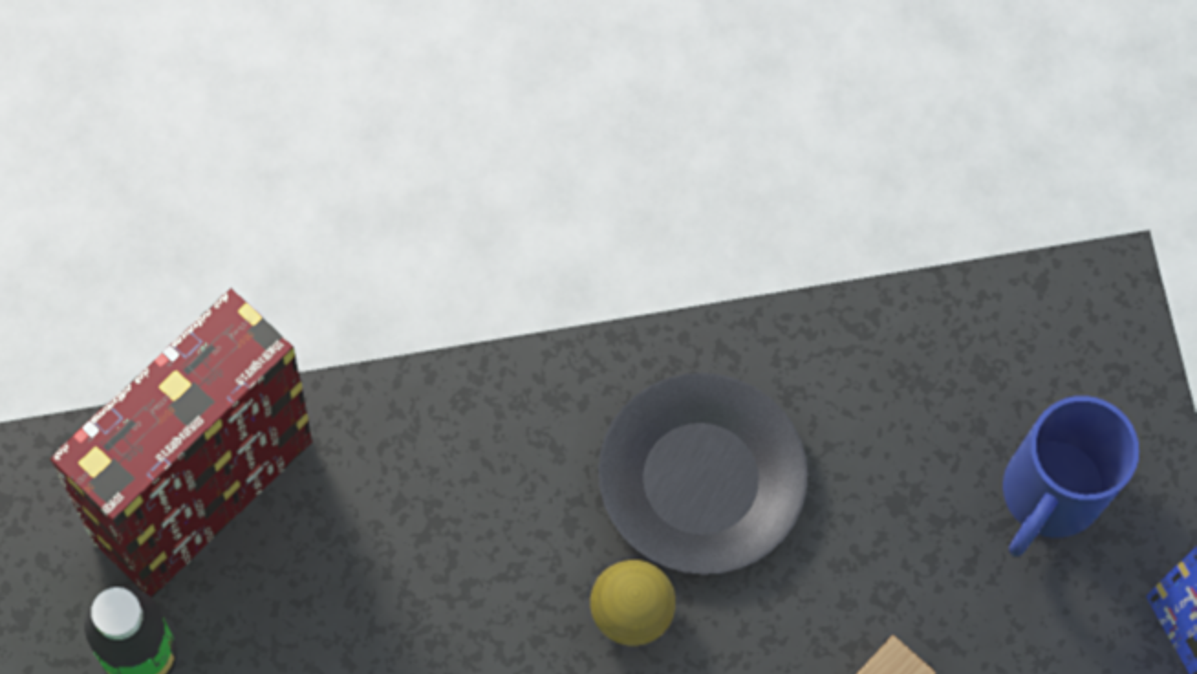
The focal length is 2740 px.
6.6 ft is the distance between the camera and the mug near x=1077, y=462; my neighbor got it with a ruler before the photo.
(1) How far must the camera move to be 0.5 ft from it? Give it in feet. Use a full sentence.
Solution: Going by the figure you gave, it's 6.1 ft.
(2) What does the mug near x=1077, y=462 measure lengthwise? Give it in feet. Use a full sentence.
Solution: The true length of the mug near x=1077, y=462, not its pixel size, is 0.4 ft.
